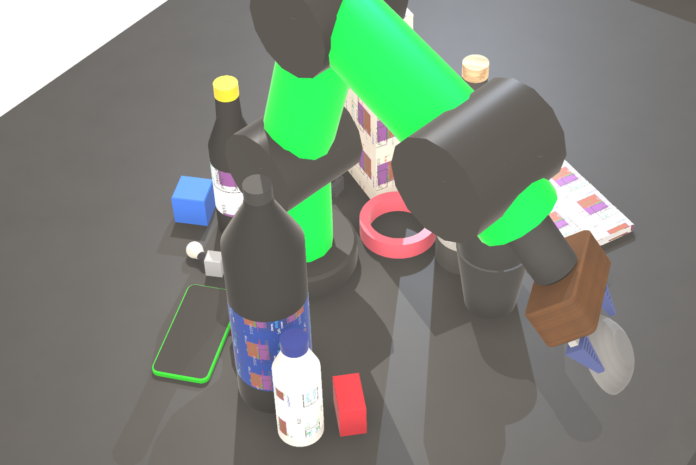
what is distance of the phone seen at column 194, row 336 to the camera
Approx. 1.54 m.

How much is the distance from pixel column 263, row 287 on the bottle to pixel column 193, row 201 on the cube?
Approx. 0.37 m.

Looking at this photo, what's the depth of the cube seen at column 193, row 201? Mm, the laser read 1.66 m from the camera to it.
1.66 m.

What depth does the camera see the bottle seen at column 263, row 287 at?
Approx. 1.32 m.

